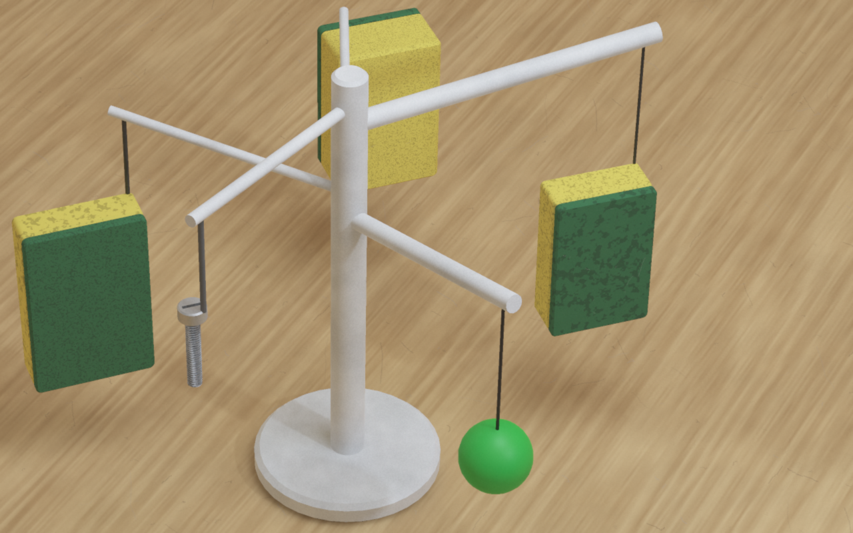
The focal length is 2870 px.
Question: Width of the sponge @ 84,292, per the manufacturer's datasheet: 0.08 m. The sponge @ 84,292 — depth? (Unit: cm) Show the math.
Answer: Actual span ≈ 8.0 cm (your figure)
Endpoints: (18, 299), (150, 287)
Span in pixels = sqrt((150 - 18)^2 + (299 - 287)^2) = 133 px
Distance = focal length * actual span / span in pixels = 2870 * 8.0 / 133 = 172.6 cm
